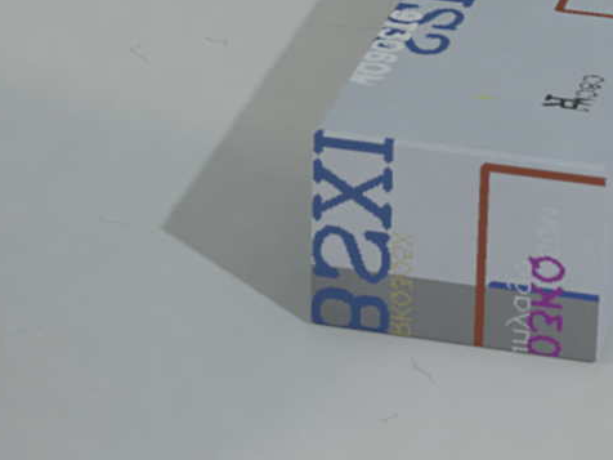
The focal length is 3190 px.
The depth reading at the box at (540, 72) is 54 cm.
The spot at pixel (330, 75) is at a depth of 62.5 cm.
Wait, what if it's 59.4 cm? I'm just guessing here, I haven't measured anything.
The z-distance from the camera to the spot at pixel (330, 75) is 62.5 cm.
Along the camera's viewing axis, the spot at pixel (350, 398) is 51.4 cm out.
